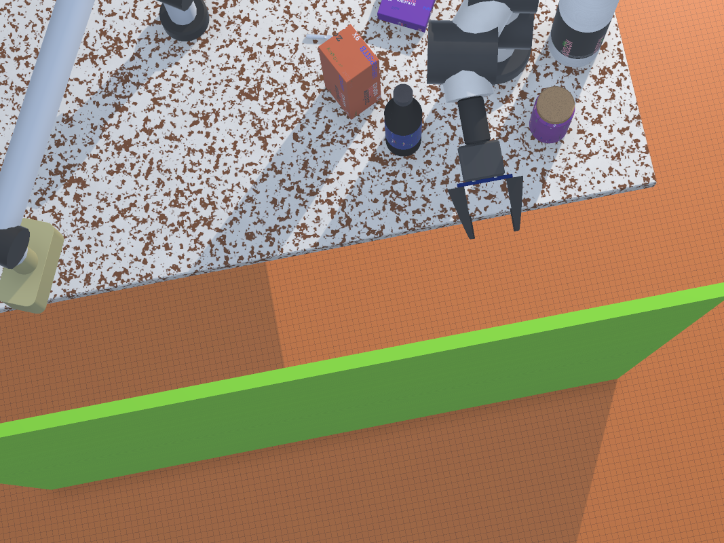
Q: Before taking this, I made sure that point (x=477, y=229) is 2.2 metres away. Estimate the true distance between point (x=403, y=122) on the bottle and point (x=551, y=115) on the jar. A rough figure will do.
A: 0.2 metres.
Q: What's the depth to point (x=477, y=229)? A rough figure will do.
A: 2.2 metres.
